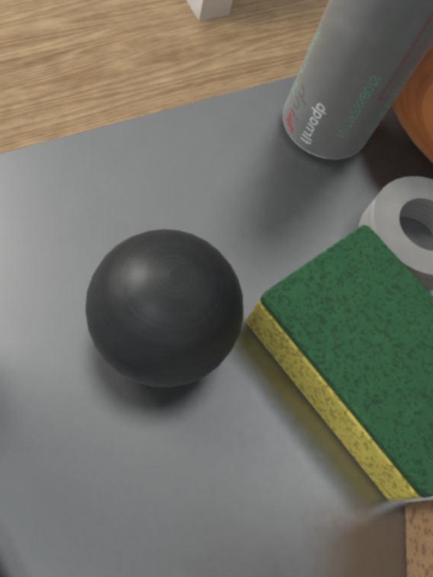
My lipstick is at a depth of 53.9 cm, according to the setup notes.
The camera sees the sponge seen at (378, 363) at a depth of 24.4 cm.
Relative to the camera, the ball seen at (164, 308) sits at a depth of 20.3 cm.
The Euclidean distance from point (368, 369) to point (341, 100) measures 13.6 cm.
